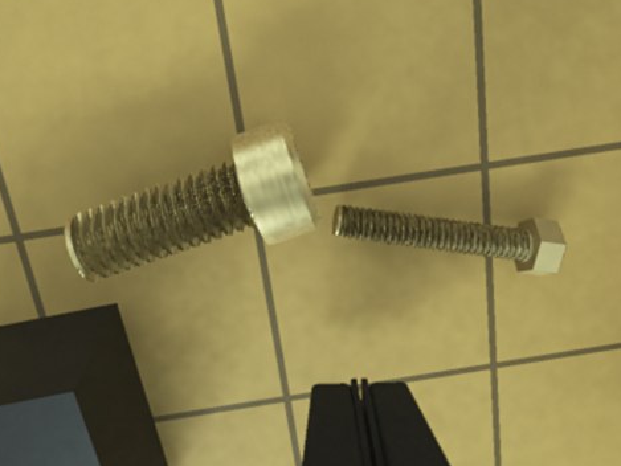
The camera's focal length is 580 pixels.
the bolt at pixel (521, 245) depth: 104mm
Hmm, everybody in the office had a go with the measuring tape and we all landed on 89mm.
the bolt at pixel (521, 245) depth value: 89mm
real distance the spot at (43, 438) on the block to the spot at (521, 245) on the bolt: 71mm
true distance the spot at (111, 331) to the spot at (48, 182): 25mm
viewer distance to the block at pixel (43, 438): 75mm
